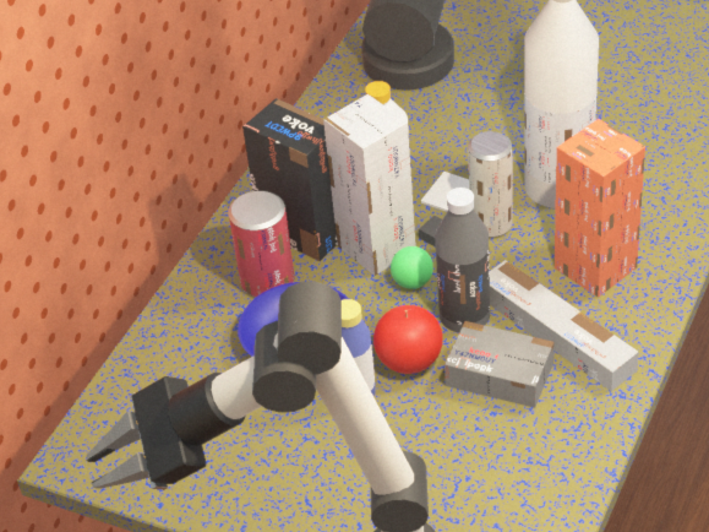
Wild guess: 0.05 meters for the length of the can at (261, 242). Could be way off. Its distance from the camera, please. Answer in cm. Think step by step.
Real size ≈ 11.9 cm
Edge pixels: (253, 191), (269, 288)
Size in the image = √((269 − 253)² + (288 − 191)²) = 98 px
Focal length ≈ 1670 px
Distance from the camera = focal length × real size / size in the image = 1670 × 11.9 / 98 = 202.8 cm
